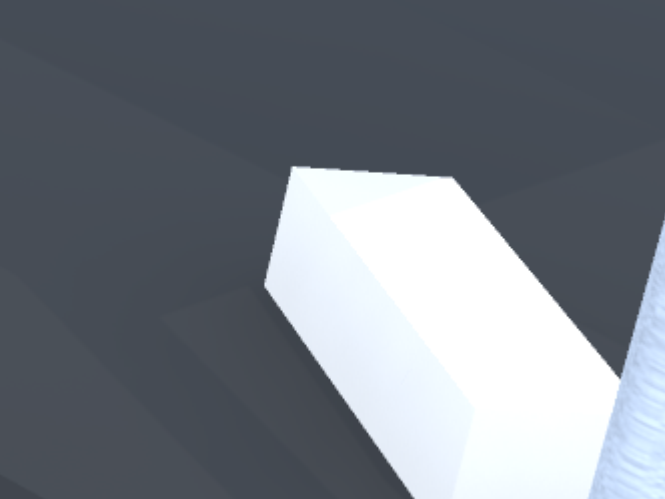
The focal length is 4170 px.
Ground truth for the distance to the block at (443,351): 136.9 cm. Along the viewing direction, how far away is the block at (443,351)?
No need to estimate: it's 136.9 cm.
